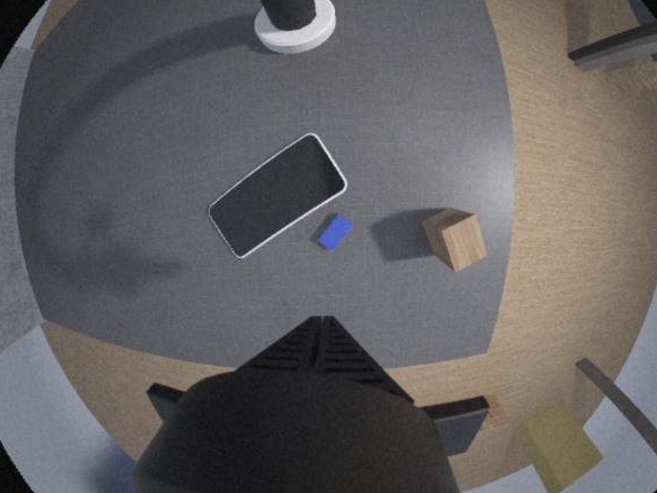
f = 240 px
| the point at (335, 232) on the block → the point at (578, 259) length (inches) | 73.9 |
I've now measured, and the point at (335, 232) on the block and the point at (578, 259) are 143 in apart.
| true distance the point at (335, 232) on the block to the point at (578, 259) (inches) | 143 |
